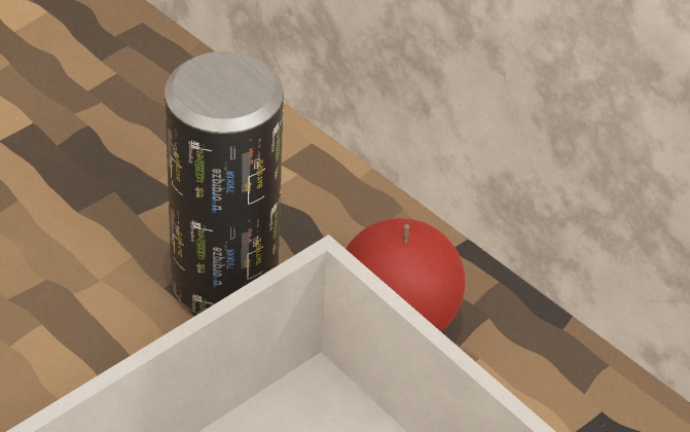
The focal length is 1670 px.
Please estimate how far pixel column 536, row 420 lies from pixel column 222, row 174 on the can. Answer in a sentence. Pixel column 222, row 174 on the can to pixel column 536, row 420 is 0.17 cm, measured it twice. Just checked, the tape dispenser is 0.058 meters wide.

0.17 cm can't be right. It looks like about 0.173 meters.

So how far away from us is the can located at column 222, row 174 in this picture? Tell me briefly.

Maybe 0.741 meters.

